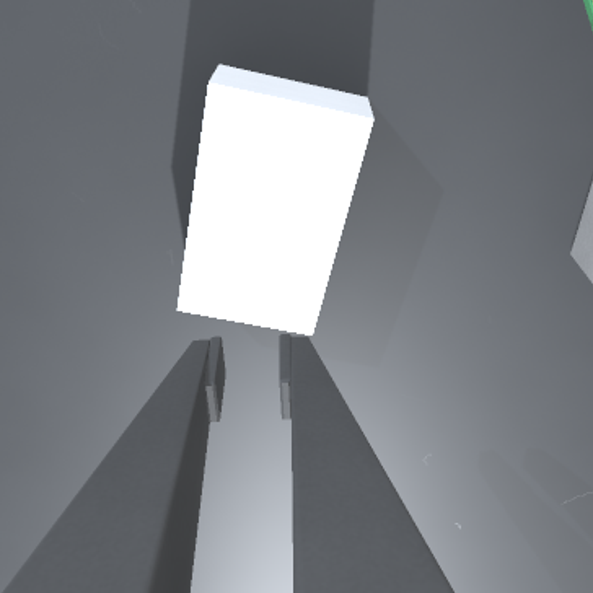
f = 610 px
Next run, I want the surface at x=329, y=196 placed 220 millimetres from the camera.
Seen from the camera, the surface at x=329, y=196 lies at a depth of 166 millimetres.
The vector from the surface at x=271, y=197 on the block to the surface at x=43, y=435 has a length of 153 millimetres.
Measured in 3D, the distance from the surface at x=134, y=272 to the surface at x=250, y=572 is 172 millimetres.
